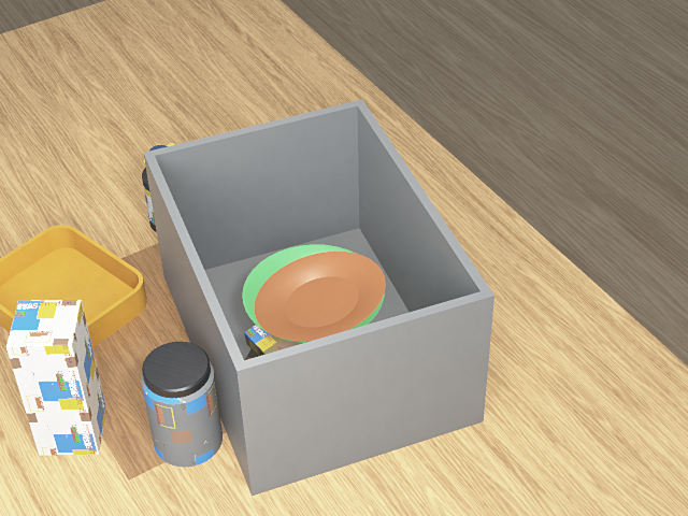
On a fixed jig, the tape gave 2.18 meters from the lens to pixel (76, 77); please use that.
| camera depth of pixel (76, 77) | 2.18 meters. |
